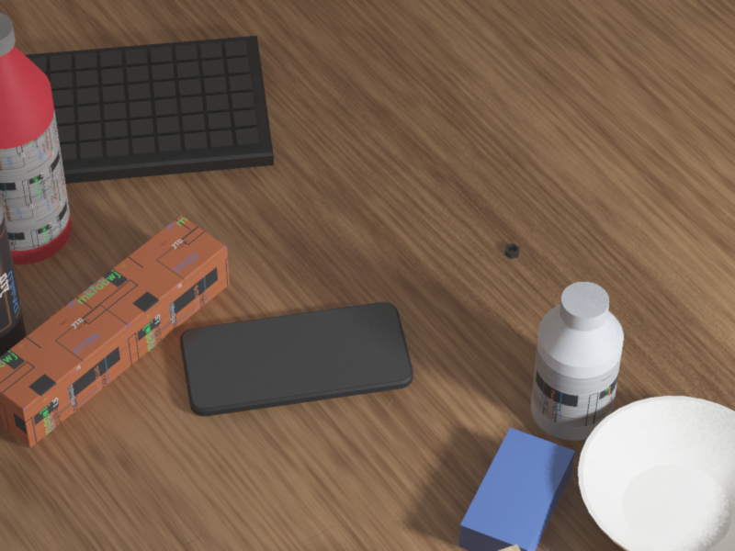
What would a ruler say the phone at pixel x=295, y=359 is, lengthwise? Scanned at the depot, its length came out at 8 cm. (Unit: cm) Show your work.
True size = 8.0 cm (from the question)
No estimate is needed, so the answer is 8.0 cm.
